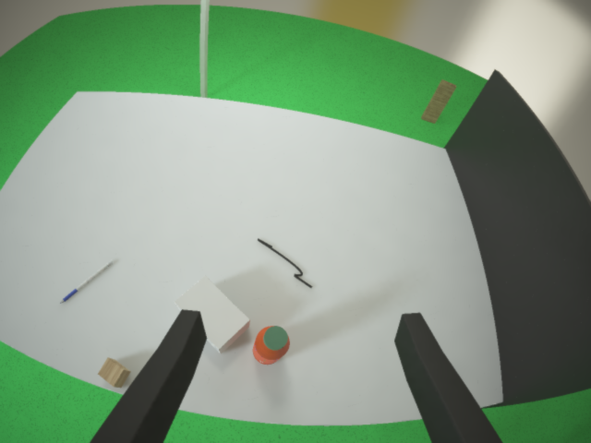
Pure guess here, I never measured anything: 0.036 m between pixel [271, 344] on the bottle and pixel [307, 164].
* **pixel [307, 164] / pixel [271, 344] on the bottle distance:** 0.468 m.
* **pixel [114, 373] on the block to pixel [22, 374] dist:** 1.191 m.
